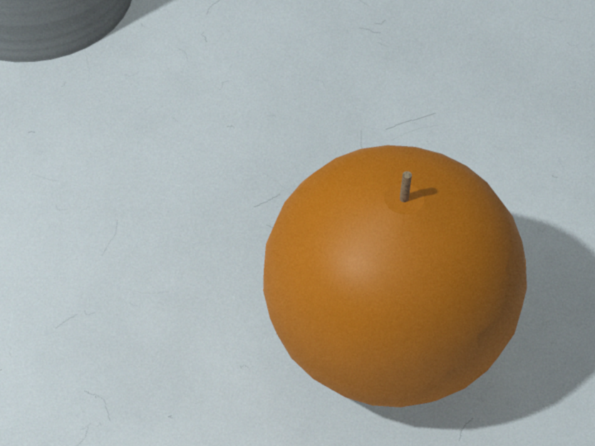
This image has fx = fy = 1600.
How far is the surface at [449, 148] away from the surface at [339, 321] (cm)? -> 12.8 cm.
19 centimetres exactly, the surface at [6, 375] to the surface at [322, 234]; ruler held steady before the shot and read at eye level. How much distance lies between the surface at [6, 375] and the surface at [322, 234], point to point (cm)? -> 19 cm.
